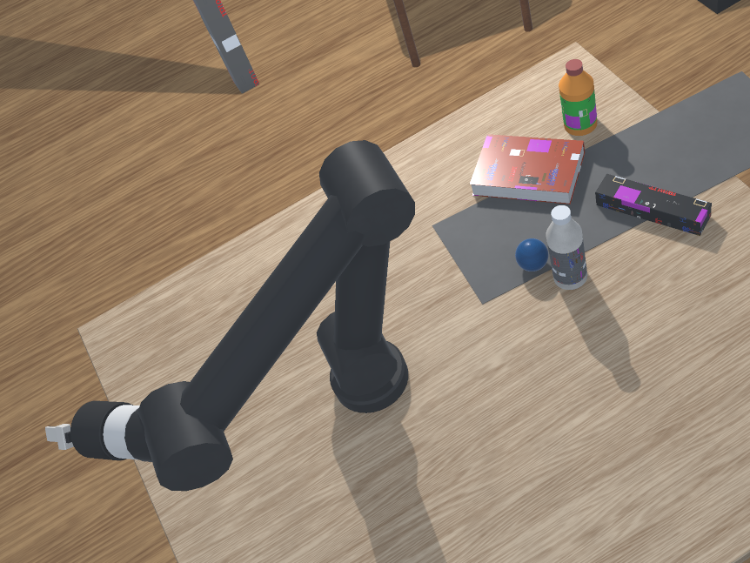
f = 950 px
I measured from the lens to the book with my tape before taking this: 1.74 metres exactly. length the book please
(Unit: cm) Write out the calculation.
Distance = 174.0 cm, as given
Opposite edges: (477, 163), (579, 172)
Size in pixels = √((579 - 477)² + (172 - 163)²) = 102 px
Actual size = distance · size in pixels / focal length = 174.0 · 102 / 950 = 18.7 cm
